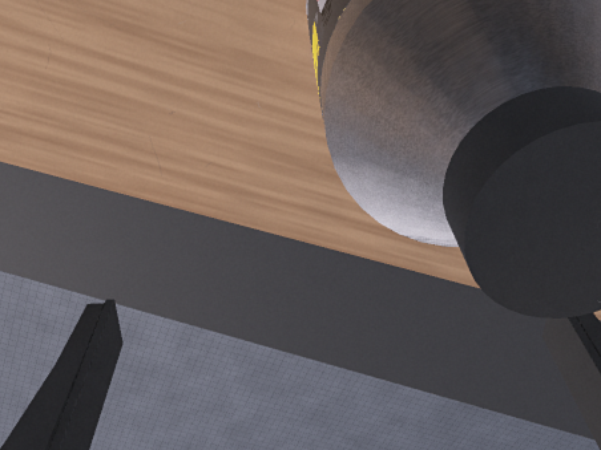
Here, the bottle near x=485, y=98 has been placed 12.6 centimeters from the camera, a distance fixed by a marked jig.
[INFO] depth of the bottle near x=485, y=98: 12.6 centimeters.
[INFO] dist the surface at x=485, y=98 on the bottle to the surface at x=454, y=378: 30.2 centimeters.
